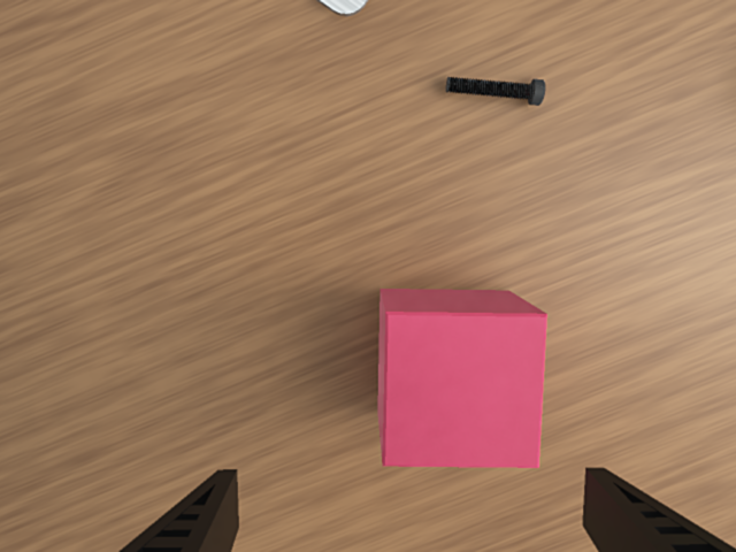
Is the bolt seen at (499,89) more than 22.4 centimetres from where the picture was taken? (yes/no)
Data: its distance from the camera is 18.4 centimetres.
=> No
